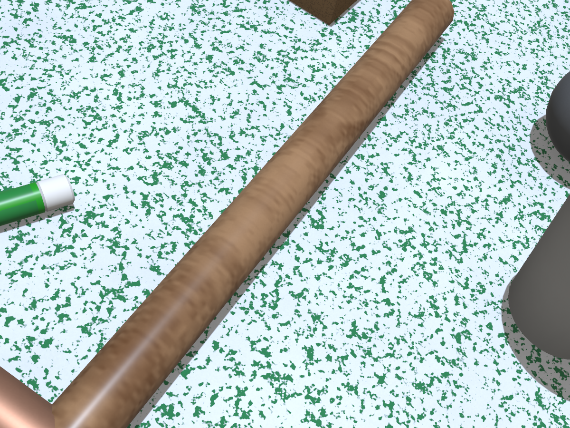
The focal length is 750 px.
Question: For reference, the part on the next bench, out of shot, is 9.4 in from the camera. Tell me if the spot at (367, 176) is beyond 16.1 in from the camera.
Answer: no

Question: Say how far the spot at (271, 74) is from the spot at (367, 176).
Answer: about 2.9 in

